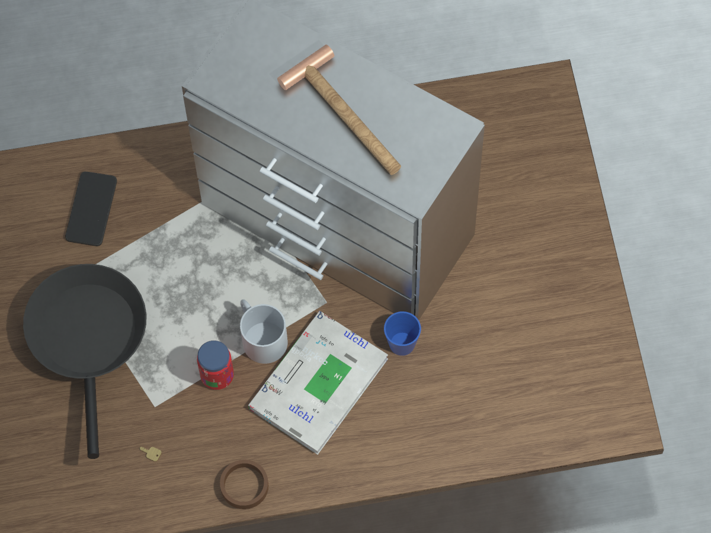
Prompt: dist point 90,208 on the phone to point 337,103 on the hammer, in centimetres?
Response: 71cm

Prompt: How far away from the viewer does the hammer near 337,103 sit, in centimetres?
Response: 403cm

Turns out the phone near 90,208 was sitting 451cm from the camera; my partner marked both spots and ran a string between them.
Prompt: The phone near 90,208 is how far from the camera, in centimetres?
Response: 451cm

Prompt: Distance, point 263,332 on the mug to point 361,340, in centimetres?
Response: 19cm

